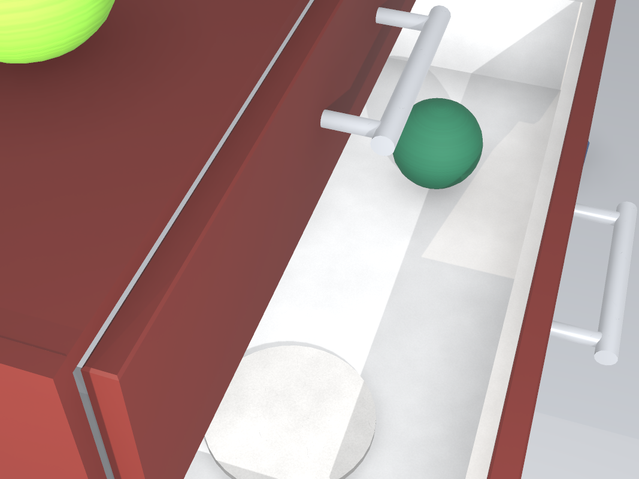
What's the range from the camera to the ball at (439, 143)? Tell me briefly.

Approximately 54.4cm.

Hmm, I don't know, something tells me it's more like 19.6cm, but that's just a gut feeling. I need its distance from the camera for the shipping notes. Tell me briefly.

About 54.4cm from the camera.

